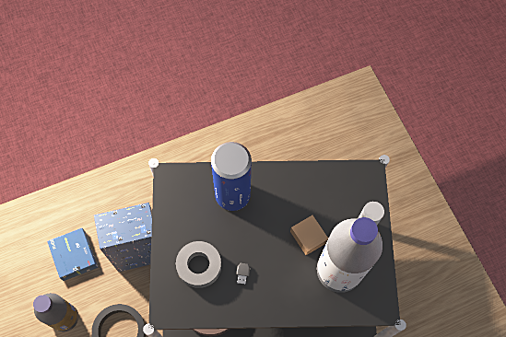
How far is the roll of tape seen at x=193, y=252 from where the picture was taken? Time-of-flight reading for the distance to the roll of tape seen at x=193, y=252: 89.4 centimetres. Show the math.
Distance from the camera = 89.4 cm (as stated)
There's nothing to calculate: the depth is 89.4 cm.
